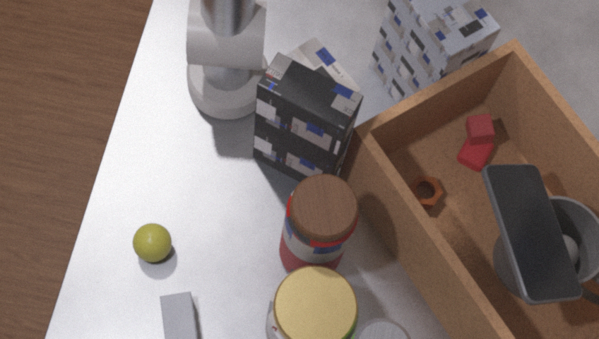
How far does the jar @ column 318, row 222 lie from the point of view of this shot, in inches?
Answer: approximately 28.2 inches
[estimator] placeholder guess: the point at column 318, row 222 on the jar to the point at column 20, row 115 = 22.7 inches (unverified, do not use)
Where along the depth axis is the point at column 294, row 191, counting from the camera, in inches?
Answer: approximately 28.6 inches
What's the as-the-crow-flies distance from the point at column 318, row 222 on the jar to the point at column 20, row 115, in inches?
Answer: approximately 52.9 inches
